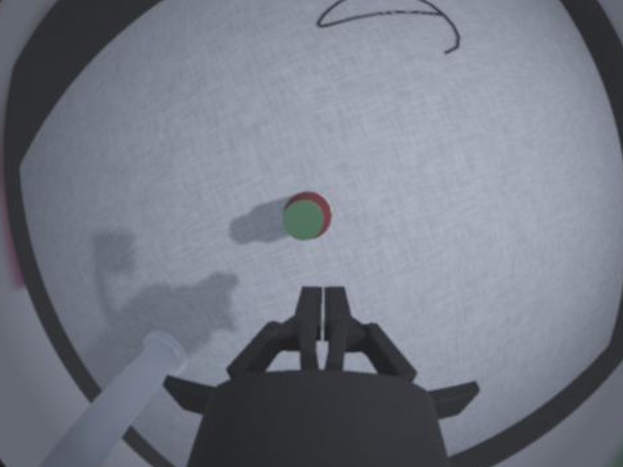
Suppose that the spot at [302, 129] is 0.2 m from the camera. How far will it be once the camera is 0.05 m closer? 0.15 m
